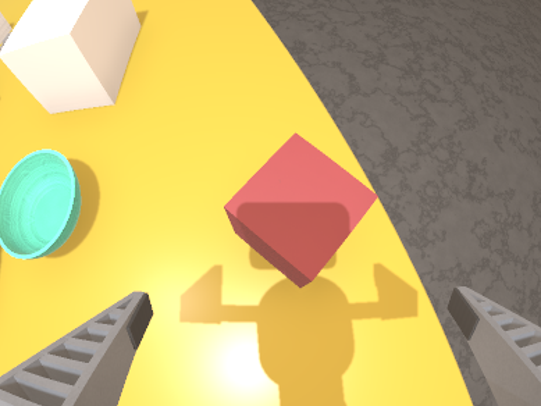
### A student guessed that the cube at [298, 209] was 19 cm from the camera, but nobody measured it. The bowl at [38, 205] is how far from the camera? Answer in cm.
I'd estimate 22.8 cm.

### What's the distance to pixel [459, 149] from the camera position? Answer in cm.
Its depth is about 111.5 cm.

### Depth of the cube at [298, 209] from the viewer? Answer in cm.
Estimated at 16.8 cm.

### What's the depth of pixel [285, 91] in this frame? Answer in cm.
Depth: 26.7 cm.

